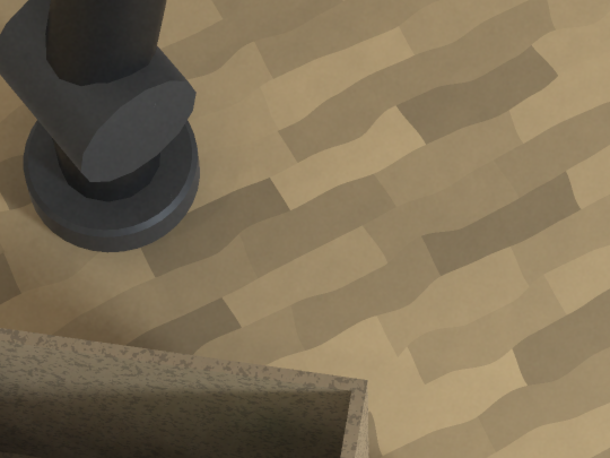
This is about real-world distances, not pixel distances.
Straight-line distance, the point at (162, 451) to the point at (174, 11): 0.39 m.
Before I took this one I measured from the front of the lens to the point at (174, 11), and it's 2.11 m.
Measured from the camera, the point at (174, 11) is 2.11 m away.
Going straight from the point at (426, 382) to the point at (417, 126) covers 0.22 m.
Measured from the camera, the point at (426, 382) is 1.97 m away.
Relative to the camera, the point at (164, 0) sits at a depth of 1.81 m.
